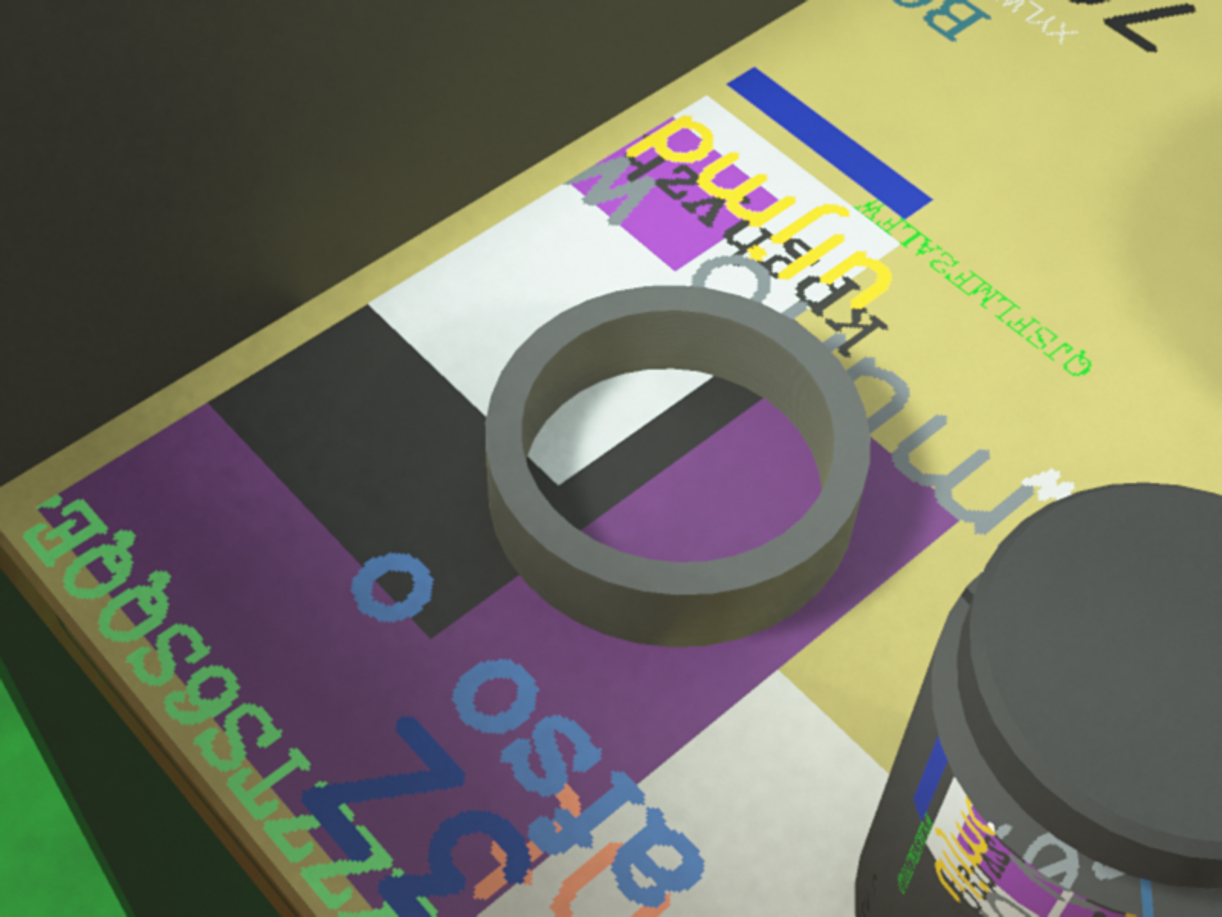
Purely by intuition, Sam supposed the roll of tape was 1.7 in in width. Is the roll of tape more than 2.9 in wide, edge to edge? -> Yes.
